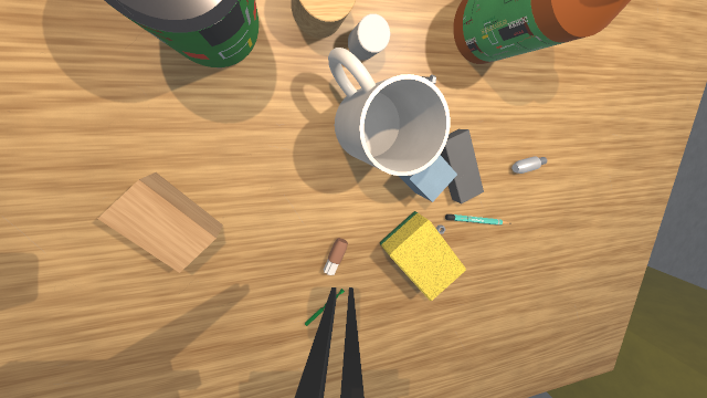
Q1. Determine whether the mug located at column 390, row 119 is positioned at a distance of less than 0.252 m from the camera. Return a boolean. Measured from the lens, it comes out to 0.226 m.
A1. True

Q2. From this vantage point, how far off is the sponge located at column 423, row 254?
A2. 0.241 m

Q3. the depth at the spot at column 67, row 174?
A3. 0.182 m

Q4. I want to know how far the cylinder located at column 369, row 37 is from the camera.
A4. 0.182 m

